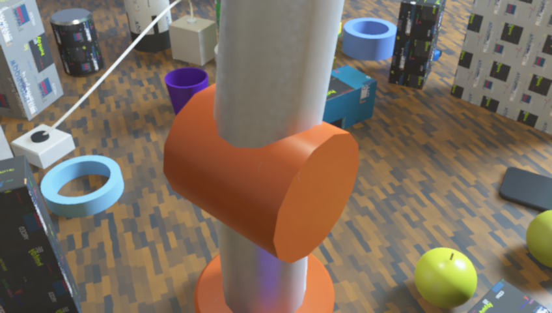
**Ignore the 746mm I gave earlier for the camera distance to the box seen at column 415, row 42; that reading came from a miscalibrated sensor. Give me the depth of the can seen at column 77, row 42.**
870mm

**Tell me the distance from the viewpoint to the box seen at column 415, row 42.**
834mm

